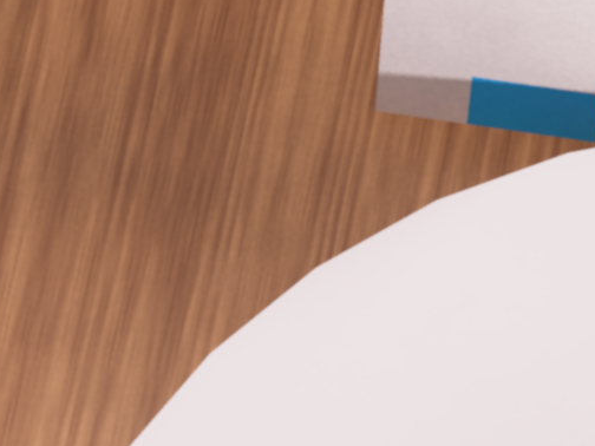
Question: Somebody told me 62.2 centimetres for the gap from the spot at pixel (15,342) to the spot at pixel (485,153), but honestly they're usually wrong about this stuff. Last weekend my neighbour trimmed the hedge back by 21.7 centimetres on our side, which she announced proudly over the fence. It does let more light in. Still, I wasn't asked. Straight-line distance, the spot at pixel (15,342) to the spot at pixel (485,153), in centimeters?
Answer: 6.8

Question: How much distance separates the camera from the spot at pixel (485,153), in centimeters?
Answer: 89

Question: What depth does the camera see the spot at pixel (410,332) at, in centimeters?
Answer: 86.2

